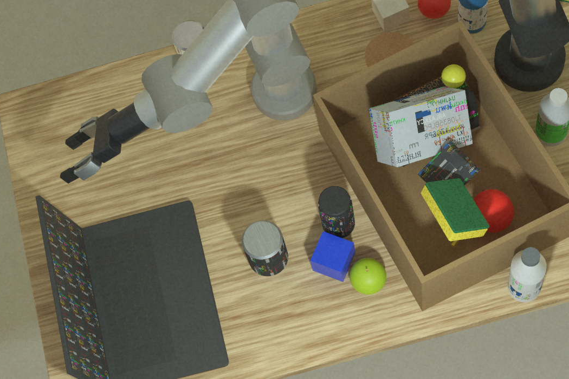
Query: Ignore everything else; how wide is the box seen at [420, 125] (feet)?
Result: 0.4 ft
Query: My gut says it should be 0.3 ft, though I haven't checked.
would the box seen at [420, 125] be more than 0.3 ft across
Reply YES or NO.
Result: YES
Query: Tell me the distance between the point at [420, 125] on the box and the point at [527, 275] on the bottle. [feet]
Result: 1 ft
